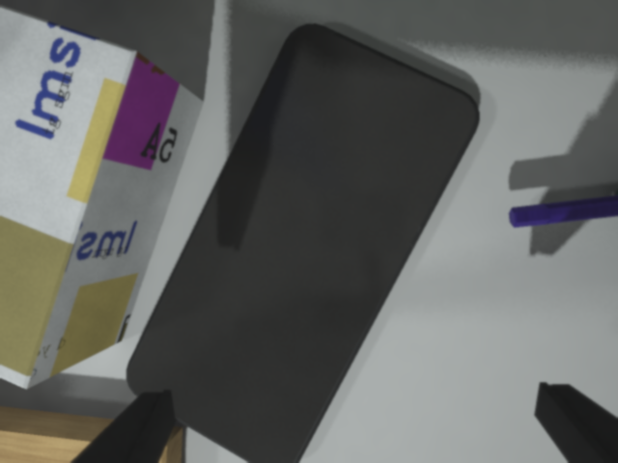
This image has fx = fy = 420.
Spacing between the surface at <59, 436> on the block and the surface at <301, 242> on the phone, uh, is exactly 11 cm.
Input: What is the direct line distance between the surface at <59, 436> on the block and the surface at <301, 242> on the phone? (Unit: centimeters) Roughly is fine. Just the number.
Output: 11
